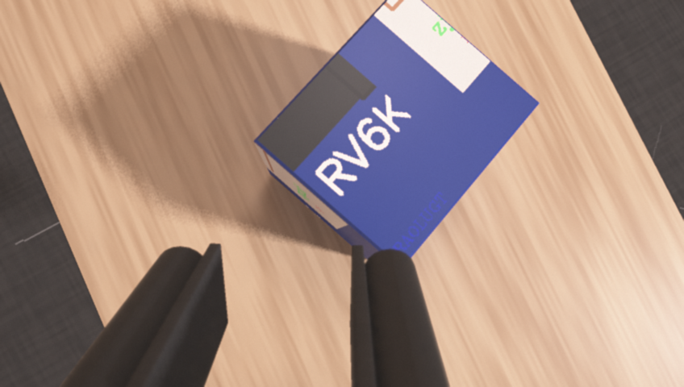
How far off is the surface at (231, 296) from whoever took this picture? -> 6.9 inches
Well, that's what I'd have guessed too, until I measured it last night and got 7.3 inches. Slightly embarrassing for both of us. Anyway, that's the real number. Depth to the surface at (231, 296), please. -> 7.3 inches
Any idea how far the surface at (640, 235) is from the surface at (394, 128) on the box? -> 5.7 inches
